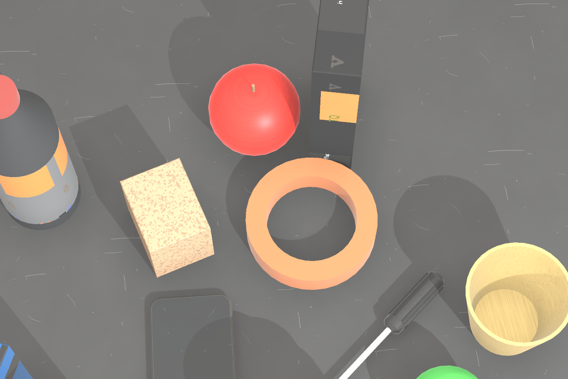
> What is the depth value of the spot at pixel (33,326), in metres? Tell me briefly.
That's 1.1 m.
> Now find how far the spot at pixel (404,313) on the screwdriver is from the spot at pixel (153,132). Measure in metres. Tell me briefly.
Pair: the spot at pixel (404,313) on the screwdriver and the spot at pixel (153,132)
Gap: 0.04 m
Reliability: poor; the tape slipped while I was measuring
It comes to 0.27 m.
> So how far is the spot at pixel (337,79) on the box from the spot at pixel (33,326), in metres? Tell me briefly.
Looks like 0.33 m.
